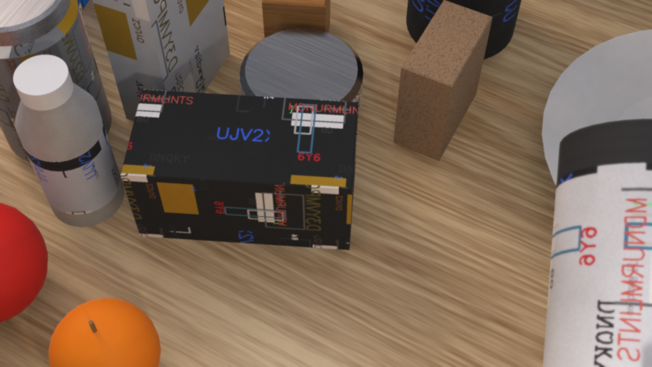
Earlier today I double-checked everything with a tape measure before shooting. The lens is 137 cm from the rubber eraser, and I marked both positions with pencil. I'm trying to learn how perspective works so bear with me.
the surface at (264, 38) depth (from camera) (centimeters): 63
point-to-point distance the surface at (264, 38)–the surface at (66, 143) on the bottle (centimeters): 18
